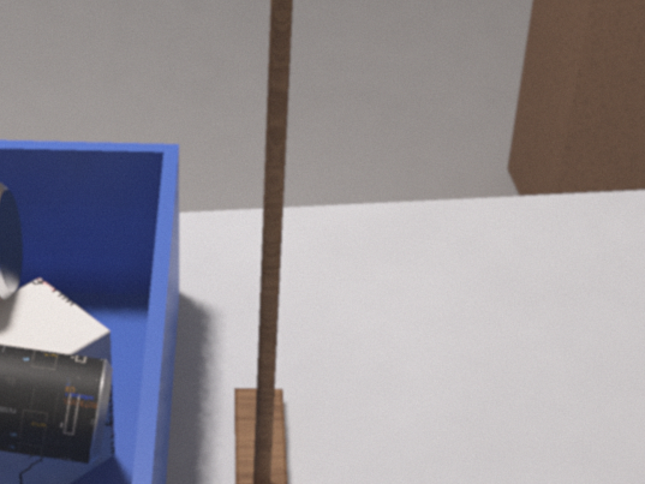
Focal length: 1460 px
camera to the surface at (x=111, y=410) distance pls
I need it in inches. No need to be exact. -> 33 inches.
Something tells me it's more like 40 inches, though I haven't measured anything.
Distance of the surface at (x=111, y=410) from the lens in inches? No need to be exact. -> 33 inches.
